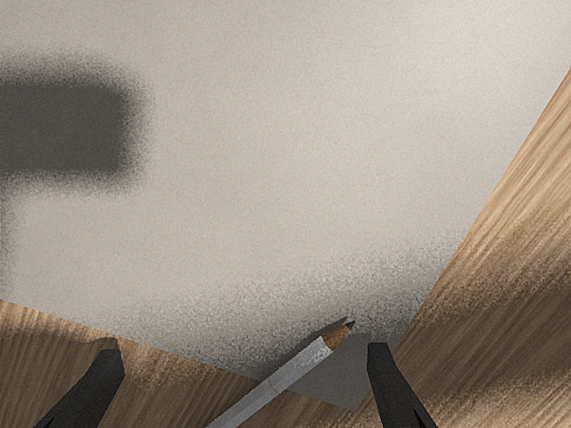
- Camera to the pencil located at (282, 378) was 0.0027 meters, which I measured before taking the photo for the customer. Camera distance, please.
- I think there's been a mix-up: it looks like 0.15 meters, not 0.0027 meters.
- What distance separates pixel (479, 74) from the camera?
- Looks like 0.12 meters.
